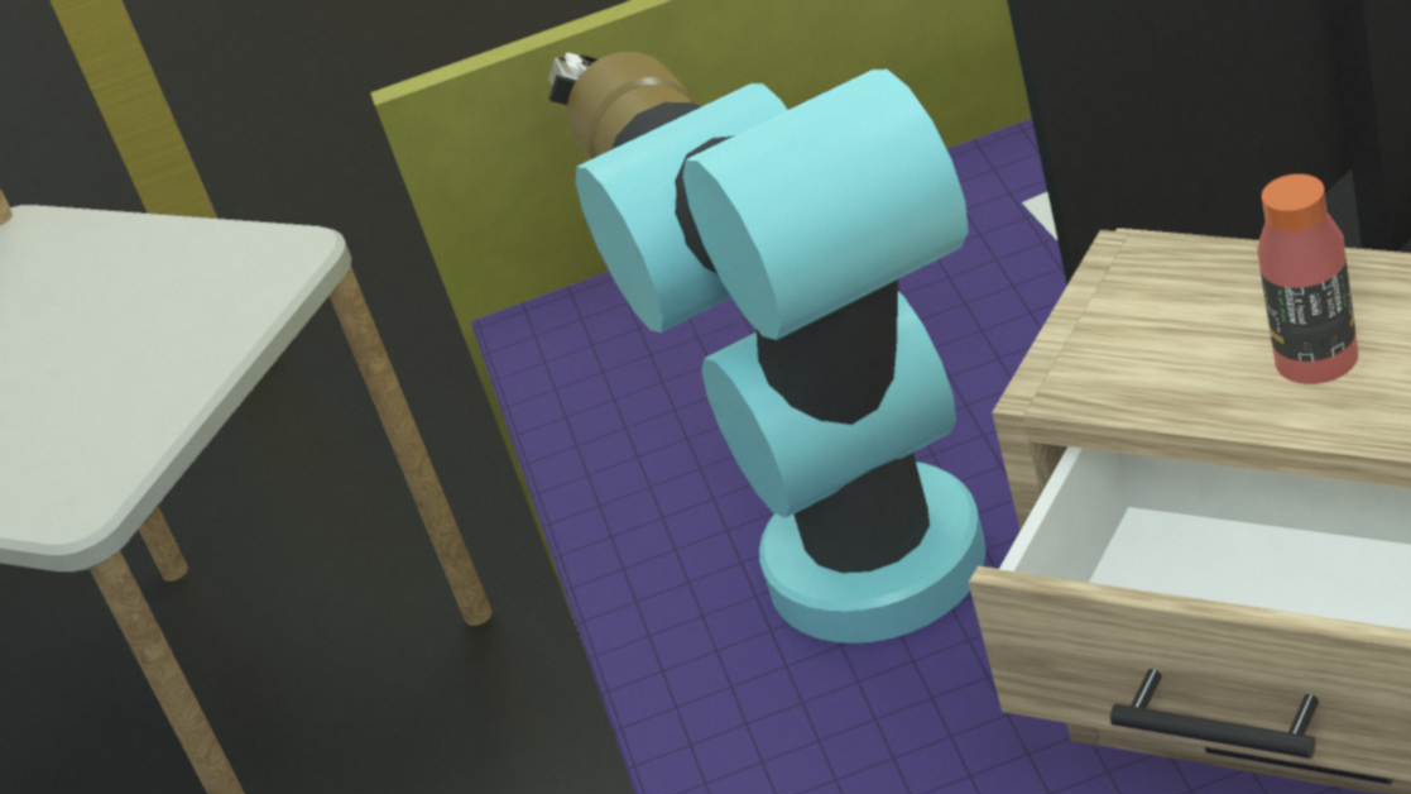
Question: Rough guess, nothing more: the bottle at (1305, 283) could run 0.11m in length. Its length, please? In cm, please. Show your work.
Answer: Depth ~ 141.2 cm
Endpoints: (1290, 176), (1320, 383)
Apparent size = sqrt((1320 - 1290)**2 + (383 - 176)**2) = 209 px
Focal length ~ 2840 px
Physical size = depth * apparent size / focal length = 141.2 * 209 / 2840 = 10.4 cm
